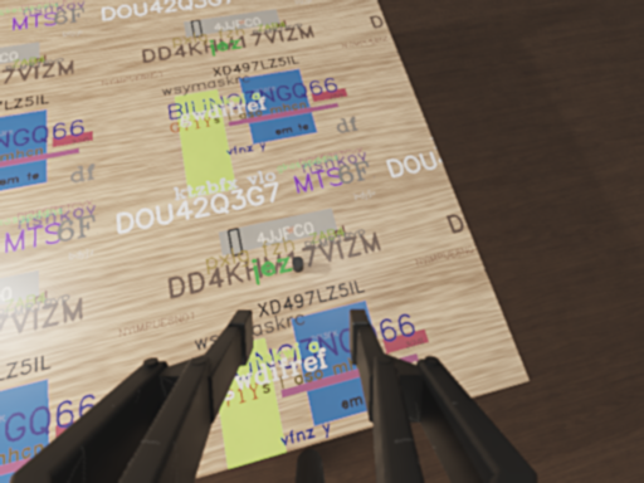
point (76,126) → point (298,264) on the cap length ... 40.9 cm
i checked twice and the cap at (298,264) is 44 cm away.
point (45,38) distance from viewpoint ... 57.4 cm
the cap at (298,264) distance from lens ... 44 cm
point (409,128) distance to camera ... 54.9 cm
